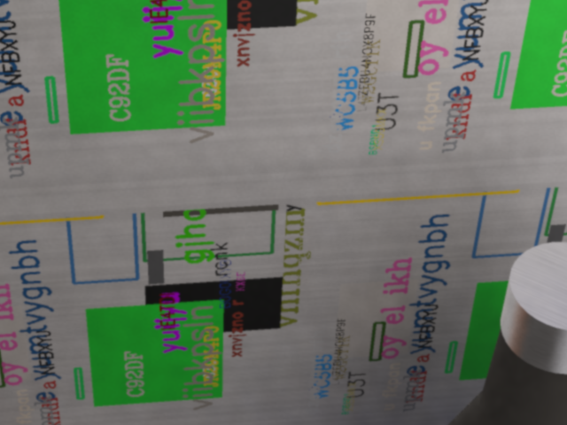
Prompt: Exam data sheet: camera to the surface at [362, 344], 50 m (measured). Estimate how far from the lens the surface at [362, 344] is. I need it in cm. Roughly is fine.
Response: It looks closer to 50 cm, so I'd double-check that 50 m.

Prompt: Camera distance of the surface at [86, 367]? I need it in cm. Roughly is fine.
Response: Around 49 cm

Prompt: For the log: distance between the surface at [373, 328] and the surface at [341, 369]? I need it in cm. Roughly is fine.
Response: Around 2 cm

